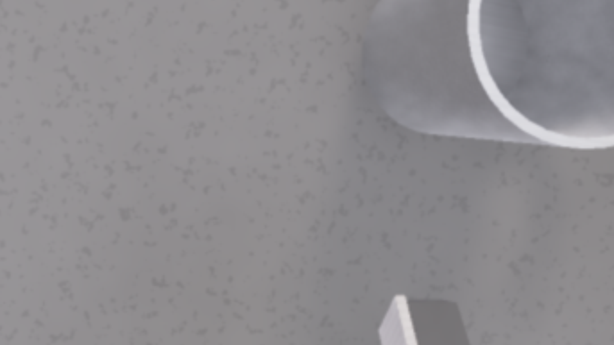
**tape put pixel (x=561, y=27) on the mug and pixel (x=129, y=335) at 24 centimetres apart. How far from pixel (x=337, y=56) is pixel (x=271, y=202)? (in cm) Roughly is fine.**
8

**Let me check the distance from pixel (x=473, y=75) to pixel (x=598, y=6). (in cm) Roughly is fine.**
9

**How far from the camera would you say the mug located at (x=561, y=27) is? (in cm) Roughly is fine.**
28

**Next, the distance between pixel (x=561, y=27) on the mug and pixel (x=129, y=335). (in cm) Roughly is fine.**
24

